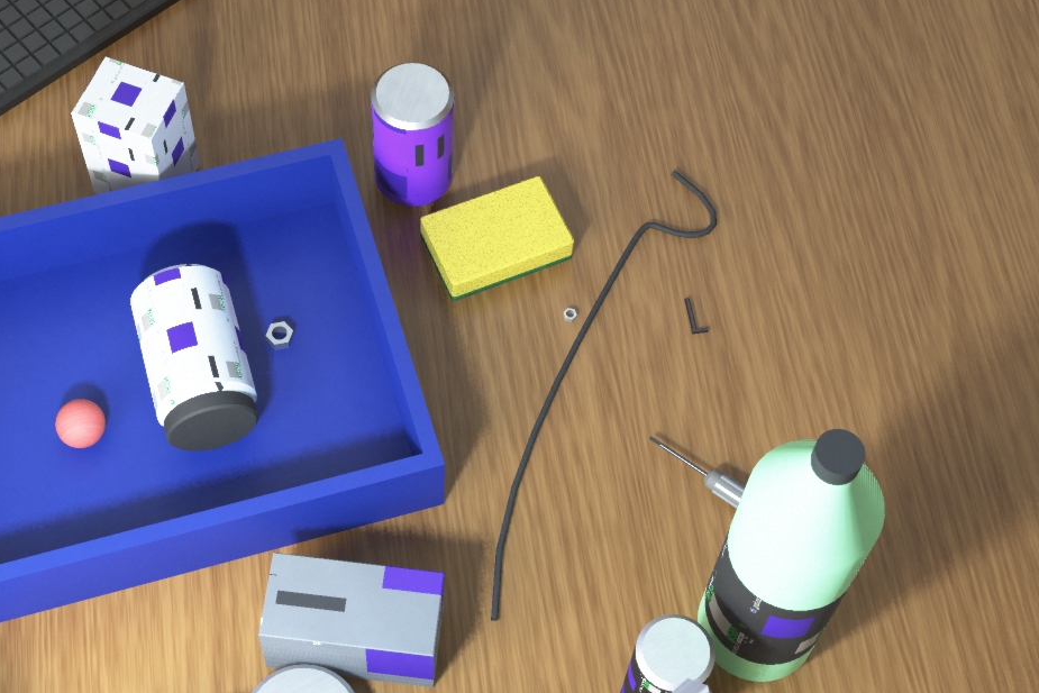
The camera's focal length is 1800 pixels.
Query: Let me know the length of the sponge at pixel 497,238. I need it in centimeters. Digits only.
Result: 11.3
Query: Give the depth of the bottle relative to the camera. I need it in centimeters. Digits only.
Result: 111.4
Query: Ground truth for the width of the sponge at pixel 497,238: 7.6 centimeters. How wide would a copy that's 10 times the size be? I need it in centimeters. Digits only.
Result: 76
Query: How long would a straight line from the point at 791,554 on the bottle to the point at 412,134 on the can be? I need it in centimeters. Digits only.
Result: 48.3
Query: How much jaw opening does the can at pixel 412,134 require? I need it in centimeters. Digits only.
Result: 6.4
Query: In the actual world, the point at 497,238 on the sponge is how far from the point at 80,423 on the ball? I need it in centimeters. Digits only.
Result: 36.5
